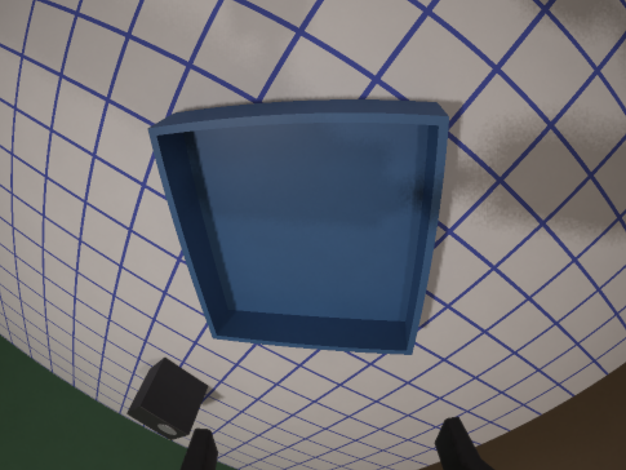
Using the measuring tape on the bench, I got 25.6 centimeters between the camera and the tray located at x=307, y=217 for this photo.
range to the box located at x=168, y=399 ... 36.5 centimeters.
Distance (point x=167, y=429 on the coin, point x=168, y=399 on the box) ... 3.7 centimeters.
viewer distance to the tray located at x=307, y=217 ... 25.6 centimeters.
